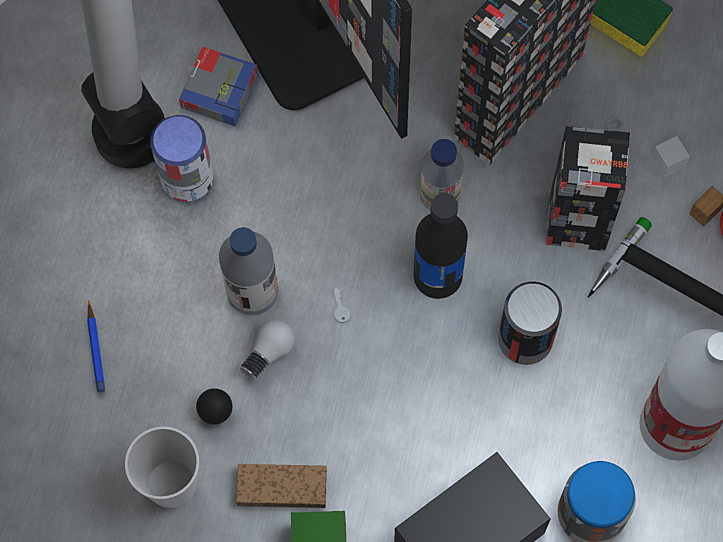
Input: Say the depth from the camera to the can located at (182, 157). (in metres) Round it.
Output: 2.2 m.
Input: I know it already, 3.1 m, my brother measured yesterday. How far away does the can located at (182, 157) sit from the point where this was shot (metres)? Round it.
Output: 3.1 m.
